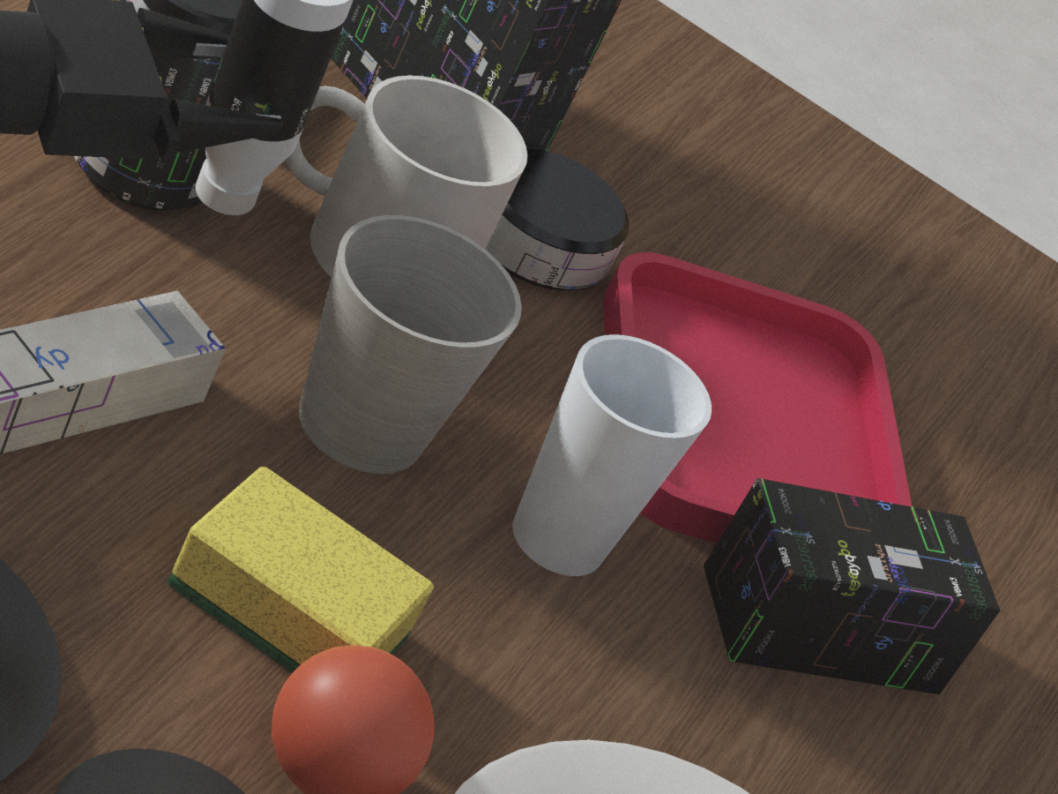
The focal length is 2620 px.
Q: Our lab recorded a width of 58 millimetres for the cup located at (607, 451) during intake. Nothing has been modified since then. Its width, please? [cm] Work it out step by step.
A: Physical size = 5.8 cm (from the question)
Answer: 5.8 cm
